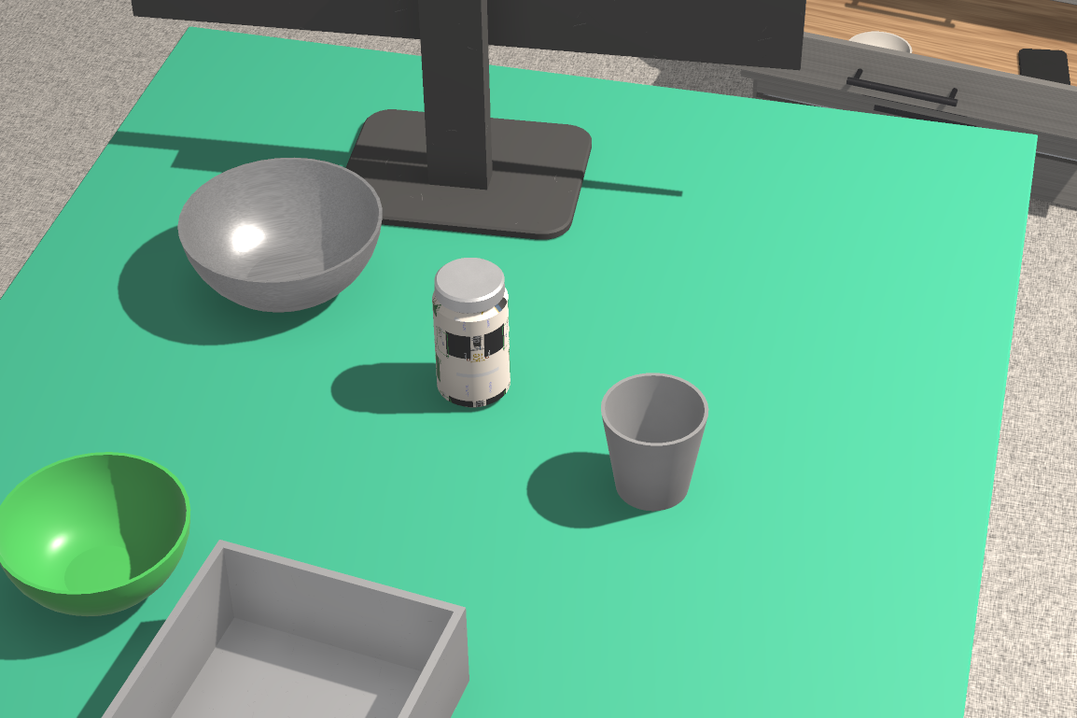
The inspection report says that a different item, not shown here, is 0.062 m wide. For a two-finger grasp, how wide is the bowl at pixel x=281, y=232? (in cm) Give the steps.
Distance ≈ 182.2 cm
Endpoints: (179, 234), (379, 234)
Size in pixels = 379 − 179 = 200 px
Focal length ≈ 2110 px
Real size = distance × size in pixels / focal length = 182.2 × 200 / 2110 = 17.3 cm
